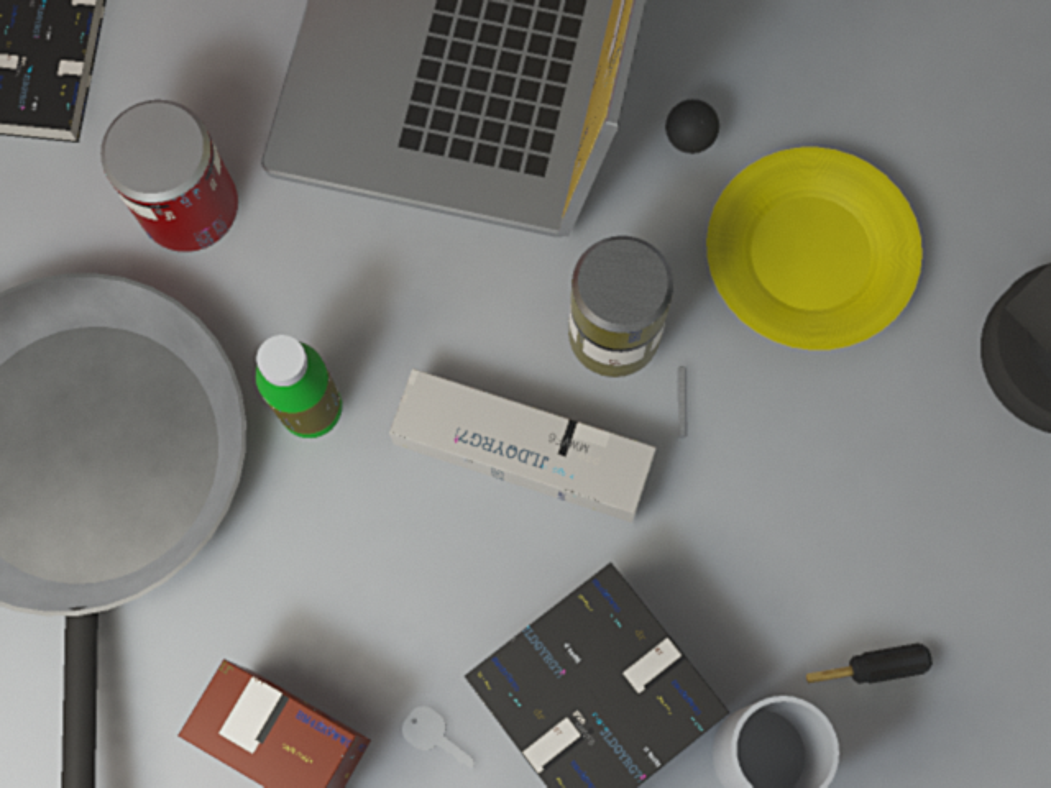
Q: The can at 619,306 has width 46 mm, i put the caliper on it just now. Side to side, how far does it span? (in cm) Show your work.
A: Physical span ≈ 4.6 cm (your figure)
So the width is 4.6 cm.
